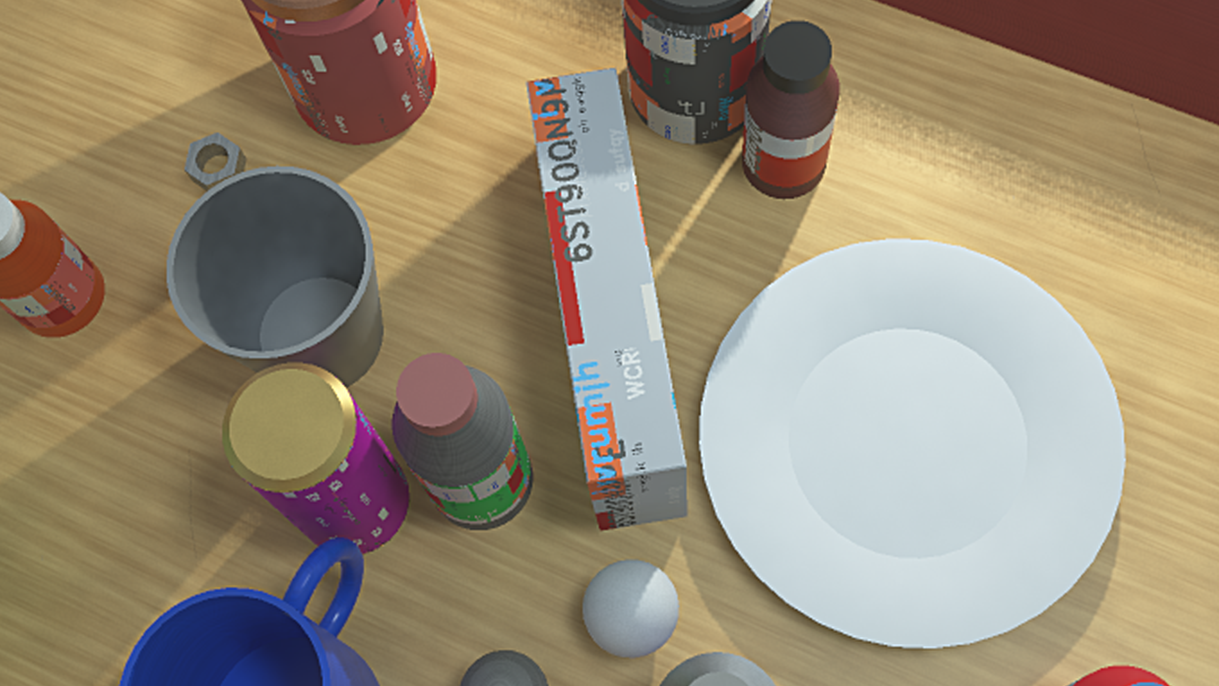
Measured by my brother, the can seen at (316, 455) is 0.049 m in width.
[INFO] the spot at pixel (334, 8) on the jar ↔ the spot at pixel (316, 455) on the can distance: 0.202 m.
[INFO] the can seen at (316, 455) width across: 0.049 m.
